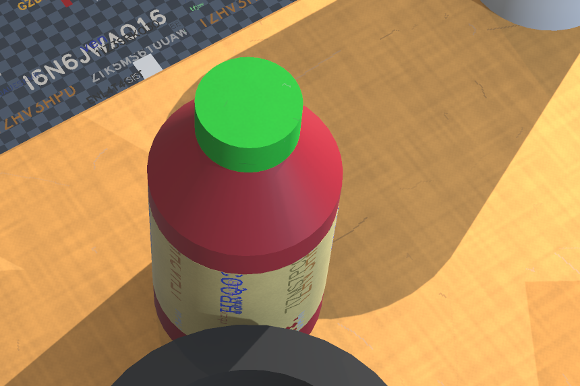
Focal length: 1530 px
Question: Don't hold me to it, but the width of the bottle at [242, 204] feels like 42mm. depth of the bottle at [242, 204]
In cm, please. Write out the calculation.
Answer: Real size ≈ 5.6 cm
Endpoints: (148, 201), (340, 193)
Apparent size = √((340 − 148)² + (201 − 193)²) = 192 px
Depth = focal length × real size / apparent size = 1530 × 5.6 / 192 = 44.6 cm
